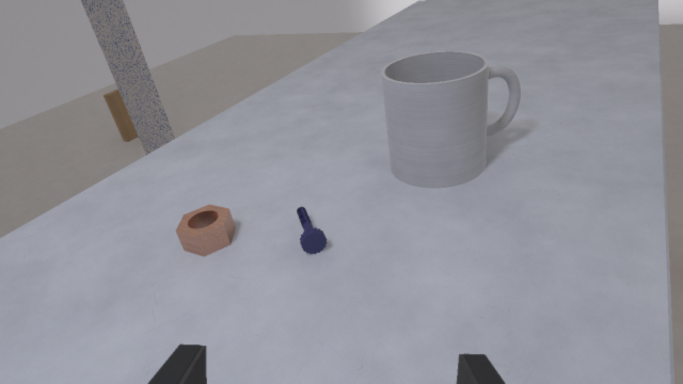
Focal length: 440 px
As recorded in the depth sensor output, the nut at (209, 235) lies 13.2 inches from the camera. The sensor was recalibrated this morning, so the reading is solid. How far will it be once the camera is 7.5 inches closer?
5.7 inches

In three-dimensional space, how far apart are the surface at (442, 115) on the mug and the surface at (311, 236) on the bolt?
5.4 inches

